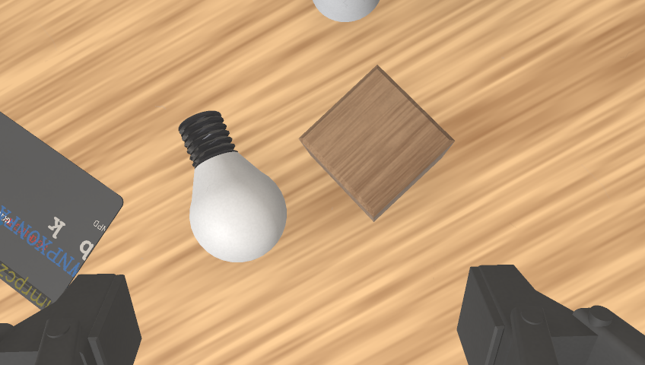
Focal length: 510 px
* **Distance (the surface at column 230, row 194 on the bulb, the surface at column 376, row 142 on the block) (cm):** 5
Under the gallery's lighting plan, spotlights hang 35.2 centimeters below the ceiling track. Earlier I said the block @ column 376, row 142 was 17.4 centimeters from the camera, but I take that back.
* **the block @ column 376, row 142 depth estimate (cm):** 15.9
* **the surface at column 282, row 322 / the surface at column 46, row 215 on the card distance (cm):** 10.5
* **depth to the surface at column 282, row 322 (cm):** 19
